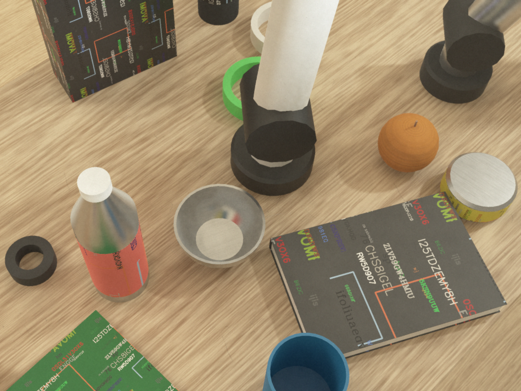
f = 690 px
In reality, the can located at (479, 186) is 3.3 in wide.
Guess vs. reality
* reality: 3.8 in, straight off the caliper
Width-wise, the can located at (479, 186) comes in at 3.8 in.
